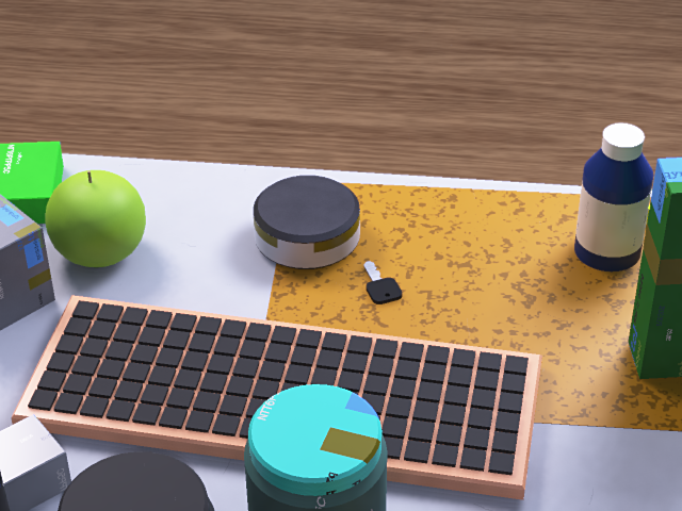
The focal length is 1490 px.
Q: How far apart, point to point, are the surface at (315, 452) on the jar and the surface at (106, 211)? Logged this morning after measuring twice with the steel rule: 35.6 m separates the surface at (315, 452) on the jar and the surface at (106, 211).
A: 35.6 m can't be right. It looks like about 35.6 cm.
